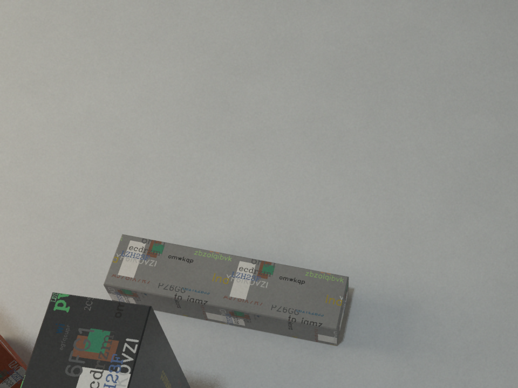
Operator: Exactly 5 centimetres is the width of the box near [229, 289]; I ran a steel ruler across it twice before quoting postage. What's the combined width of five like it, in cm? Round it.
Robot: 25 centimetres.
